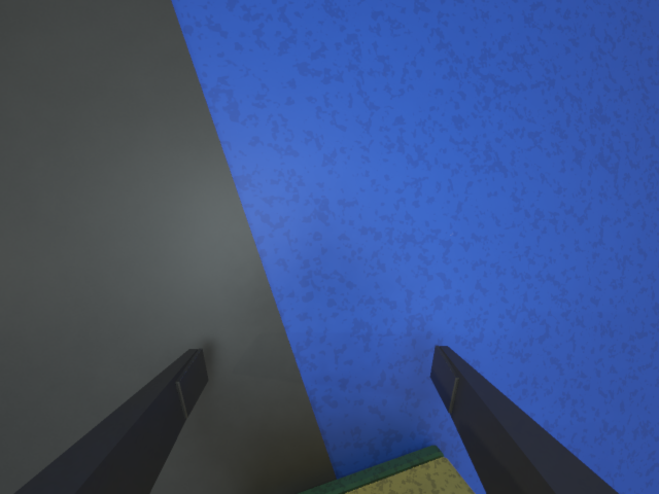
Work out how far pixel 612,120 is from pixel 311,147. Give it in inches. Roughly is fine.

roughly 7in

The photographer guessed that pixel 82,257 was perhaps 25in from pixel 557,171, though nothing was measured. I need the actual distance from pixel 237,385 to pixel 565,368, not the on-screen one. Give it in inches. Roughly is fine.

roughly 7in

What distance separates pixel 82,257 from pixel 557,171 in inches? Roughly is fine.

roughly 9in

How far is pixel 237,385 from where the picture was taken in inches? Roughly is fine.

roughly 4in

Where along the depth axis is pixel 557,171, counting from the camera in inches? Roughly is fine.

roughly 5in

